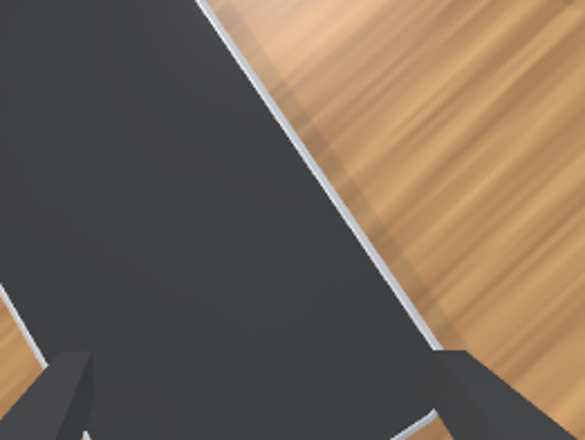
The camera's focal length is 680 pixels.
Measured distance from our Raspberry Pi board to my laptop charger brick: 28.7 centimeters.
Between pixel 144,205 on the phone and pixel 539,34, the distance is 9.7 centimeters.
